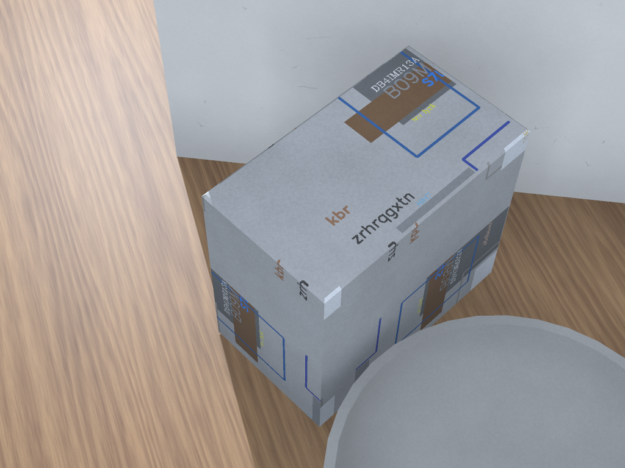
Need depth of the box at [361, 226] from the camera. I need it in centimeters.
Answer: About 27.1 cm.
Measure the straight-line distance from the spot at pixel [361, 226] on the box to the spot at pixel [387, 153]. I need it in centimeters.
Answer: About 2.6 cm.
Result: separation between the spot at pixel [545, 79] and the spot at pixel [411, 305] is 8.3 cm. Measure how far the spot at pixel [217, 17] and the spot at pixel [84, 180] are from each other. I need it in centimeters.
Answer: About 8.8 cm.
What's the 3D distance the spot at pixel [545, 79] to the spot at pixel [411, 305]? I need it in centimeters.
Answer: 8.3 cm.
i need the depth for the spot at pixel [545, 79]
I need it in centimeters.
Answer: About 32.4 cm.
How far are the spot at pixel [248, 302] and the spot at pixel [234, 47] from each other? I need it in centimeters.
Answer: About 8.5 cm.
